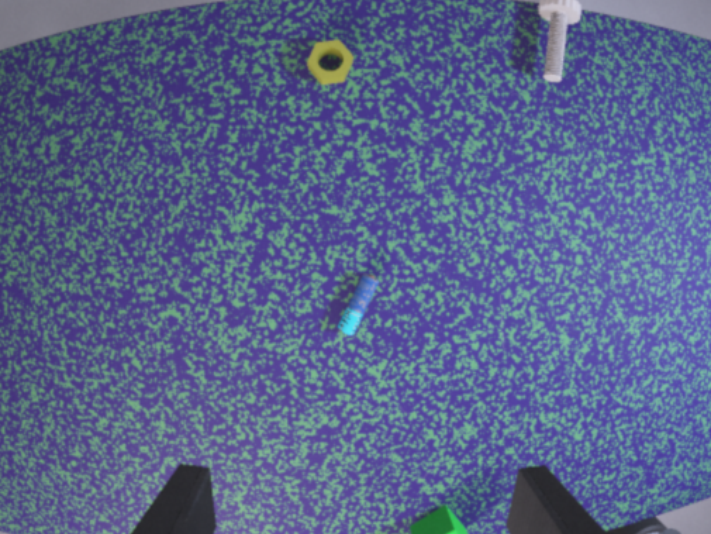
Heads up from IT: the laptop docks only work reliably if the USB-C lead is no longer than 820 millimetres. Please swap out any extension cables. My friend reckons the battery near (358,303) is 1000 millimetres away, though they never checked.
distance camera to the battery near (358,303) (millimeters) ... 376
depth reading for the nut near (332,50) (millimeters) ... 354
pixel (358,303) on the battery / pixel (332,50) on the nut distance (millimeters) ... 208
